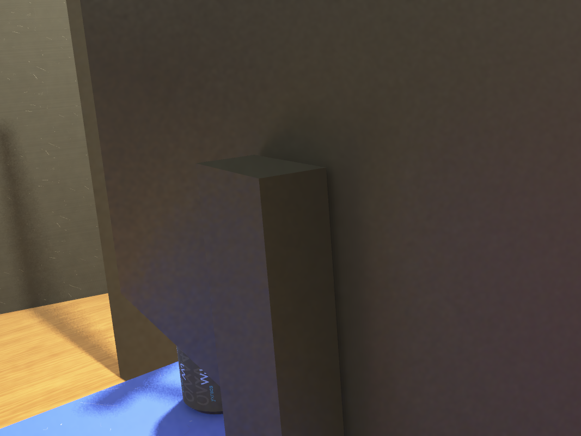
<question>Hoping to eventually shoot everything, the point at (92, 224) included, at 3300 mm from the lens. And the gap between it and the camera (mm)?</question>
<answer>The point at (92, 224) sits about 2957 mm away.</answer>
